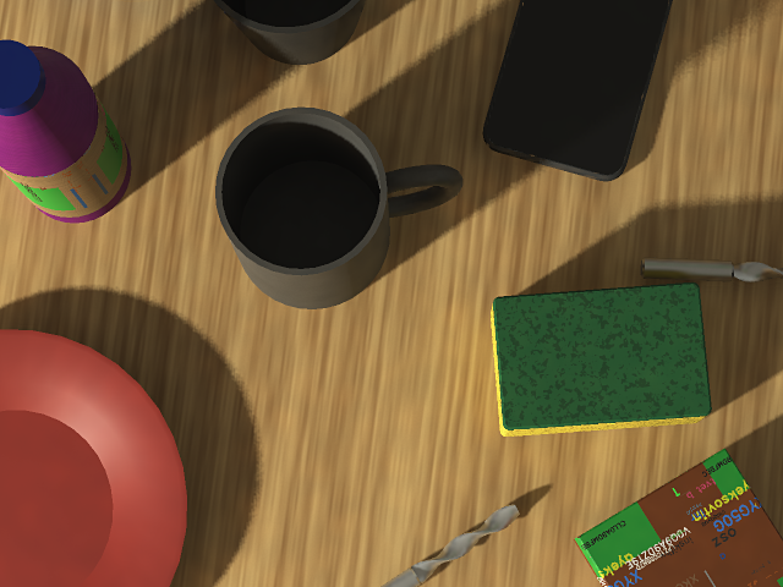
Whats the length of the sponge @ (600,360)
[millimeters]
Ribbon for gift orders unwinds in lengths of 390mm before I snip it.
100
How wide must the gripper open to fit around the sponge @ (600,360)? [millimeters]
66
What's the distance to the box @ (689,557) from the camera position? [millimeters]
956
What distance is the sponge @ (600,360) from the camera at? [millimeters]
961
